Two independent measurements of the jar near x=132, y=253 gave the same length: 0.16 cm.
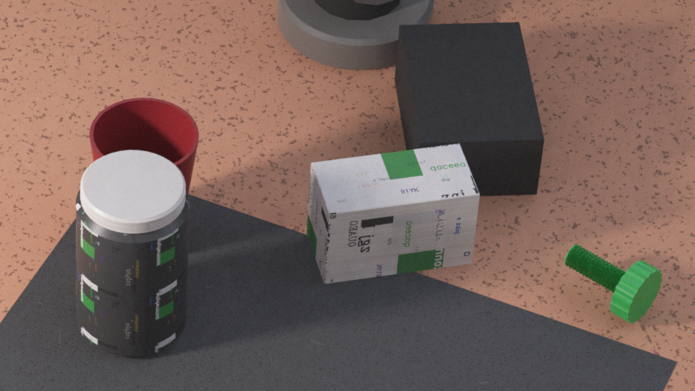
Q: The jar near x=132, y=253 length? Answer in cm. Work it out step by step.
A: 0.16 cm can't be right, so I'll go by the picture.
Depth ≈ 244.1 cm
Edge pixels: (132, 150), (132, 356)
Size in the image = 356 − 150 = 206 px
Focal length ≈ 3170 px
True size = depth × size in the image ÷ focal length = 244.1 × 206 ÷ 3170 = 15.9 cm
